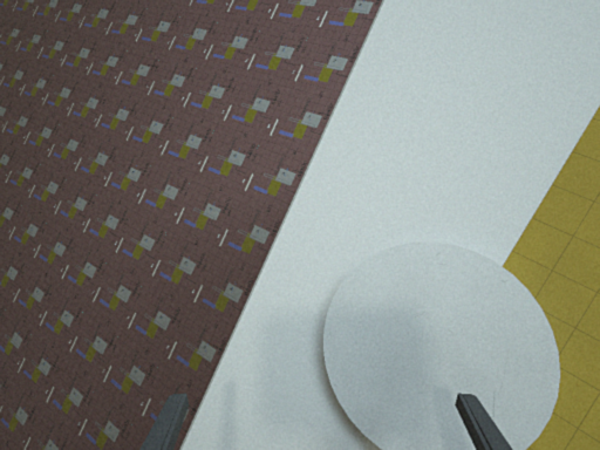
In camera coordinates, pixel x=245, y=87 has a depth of 1.315 m.
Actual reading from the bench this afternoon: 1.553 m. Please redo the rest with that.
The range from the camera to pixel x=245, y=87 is 1.553 m.
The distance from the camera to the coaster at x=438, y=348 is 0.154 m.
